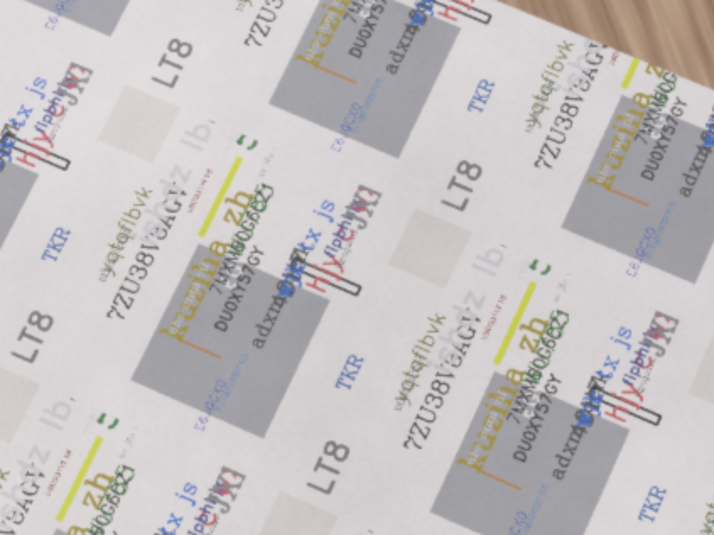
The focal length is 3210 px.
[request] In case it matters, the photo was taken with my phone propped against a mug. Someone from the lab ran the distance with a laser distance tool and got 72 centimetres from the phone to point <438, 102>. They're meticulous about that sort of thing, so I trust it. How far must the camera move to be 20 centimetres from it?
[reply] 52 centimetres
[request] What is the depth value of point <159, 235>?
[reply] 71 centimetres
